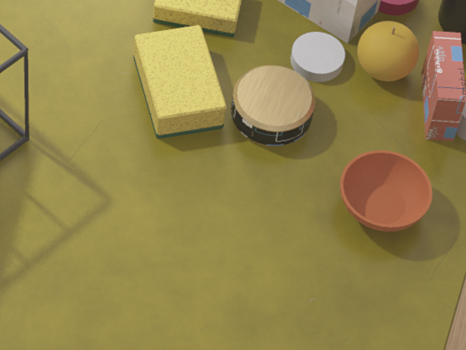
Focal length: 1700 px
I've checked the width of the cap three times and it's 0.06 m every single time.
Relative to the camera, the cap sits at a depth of 1.96 m.
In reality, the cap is 0.06 m wide.
